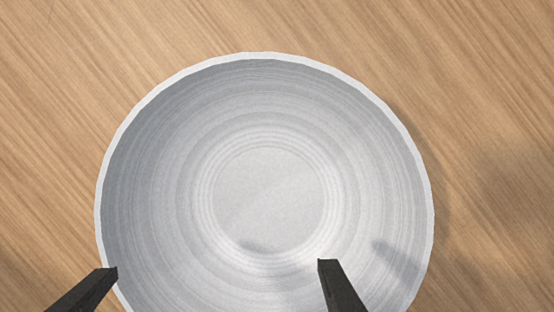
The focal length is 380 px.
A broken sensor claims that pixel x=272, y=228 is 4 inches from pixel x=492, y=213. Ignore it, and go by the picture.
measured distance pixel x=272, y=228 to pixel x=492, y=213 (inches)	5
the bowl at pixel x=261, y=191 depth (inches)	9
